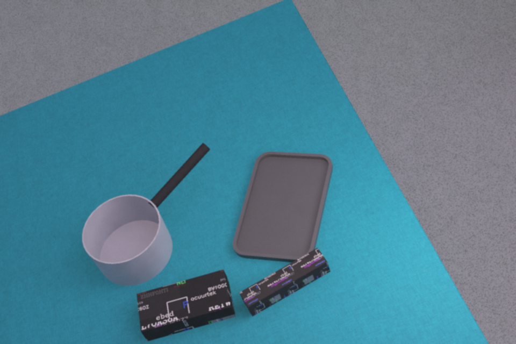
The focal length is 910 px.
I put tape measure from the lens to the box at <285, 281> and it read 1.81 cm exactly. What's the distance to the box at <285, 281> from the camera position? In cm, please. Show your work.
1.81 cm can't be right, so I'll go by the picture.
Physical size ≈ 5.5 cm
Endpoints: (278, 269), (292, 293)
Size in pixels = √((292 - 278)² + (293 - 269)²) = 28 px
Distance from the camera = focal length · physical size / size in pixels = 910 · 5.5 / 28 = 178.8 cm
